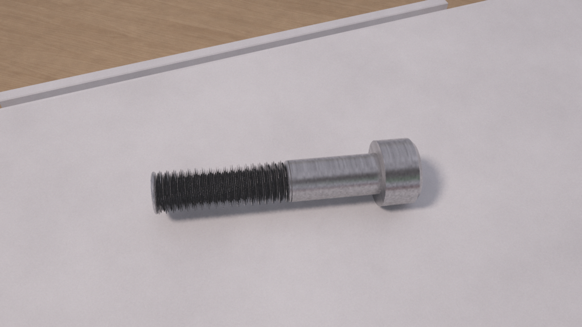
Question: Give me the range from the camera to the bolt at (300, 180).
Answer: 269 mm.

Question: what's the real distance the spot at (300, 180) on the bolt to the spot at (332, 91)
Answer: 91 mm.

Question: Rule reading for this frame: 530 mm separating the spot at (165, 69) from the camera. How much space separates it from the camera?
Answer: 530 mm.

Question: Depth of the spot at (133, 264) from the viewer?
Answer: 255 mm.

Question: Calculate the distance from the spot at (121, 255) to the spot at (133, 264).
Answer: 7 mm.

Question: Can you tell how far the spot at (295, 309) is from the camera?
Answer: 244 mm.

